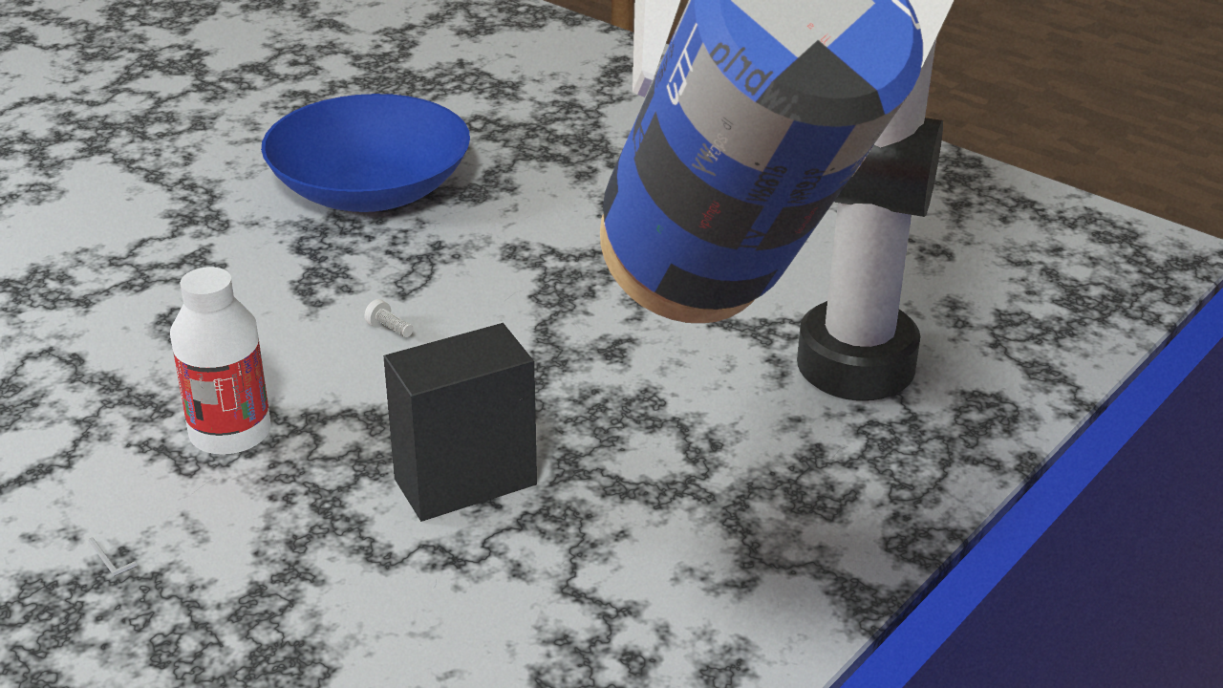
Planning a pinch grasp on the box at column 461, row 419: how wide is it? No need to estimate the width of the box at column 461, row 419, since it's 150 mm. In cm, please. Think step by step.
Real span: about 15.0 cm, as given
No estimate is needed, so the answer is 15.0 cm.
